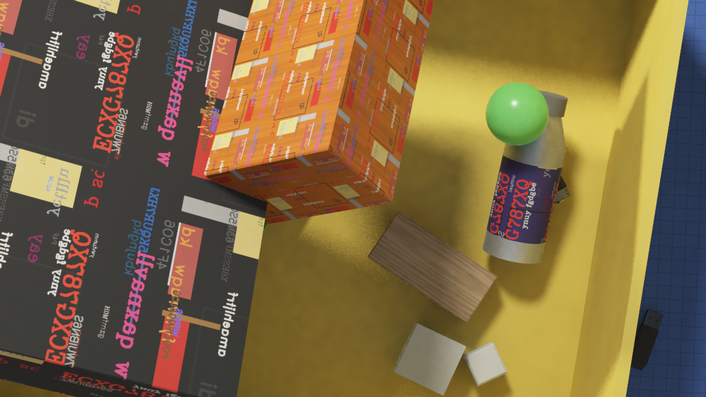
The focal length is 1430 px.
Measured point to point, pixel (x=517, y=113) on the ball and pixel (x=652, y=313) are 7.9 in apart.
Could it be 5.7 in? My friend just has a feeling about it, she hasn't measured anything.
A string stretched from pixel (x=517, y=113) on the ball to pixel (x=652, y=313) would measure 7.9 in.
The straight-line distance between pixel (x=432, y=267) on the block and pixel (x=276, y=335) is 5.1 in.
